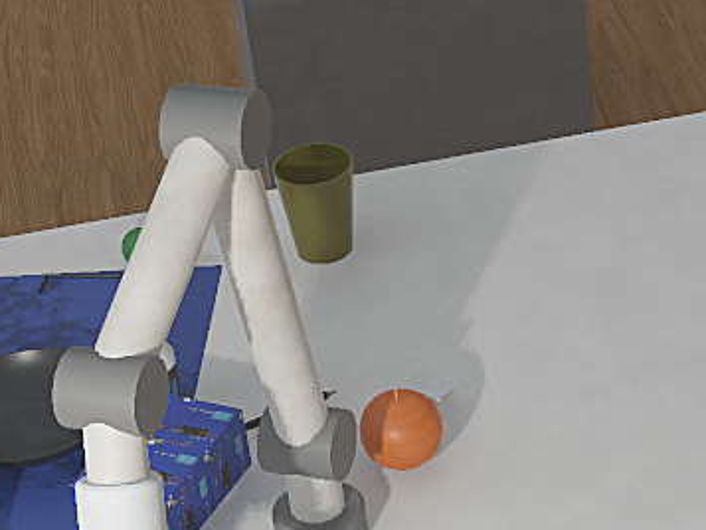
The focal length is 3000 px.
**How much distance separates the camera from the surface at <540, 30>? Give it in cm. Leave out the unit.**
473

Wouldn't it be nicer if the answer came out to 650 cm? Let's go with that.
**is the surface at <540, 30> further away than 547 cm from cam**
nope

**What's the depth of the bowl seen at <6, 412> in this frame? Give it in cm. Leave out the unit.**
298

